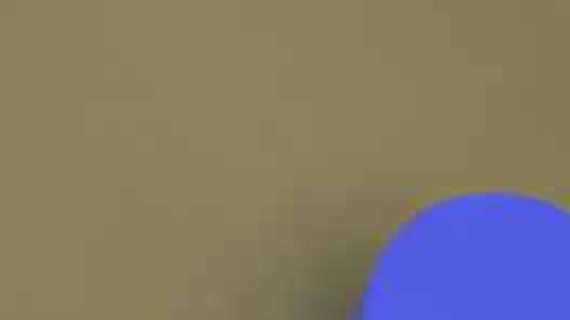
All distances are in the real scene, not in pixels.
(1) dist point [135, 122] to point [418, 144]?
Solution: 5.8 cm
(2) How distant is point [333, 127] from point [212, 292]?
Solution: 4.3 cm
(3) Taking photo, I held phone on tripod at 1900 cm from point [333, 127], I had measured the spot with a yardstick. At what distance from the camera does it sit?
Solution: About 23.5 cm, going by the photo. Is 1900 cm a typo?
